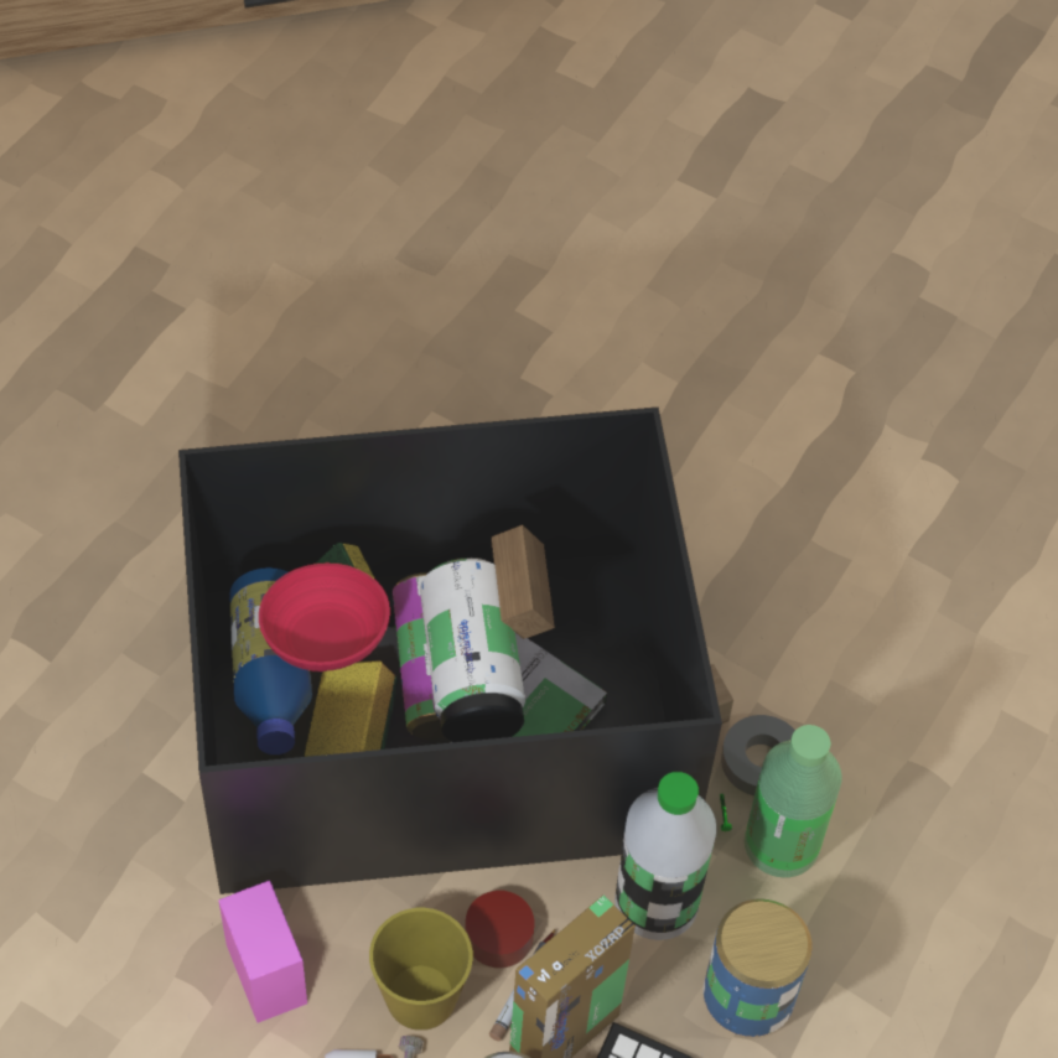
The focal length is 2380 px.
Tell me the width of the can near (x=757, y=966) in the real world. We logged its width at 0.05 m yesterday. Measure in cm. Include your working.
Physical size = 5.0 cm (given)
No estimate is needed, so the answer is 5.0 cm.
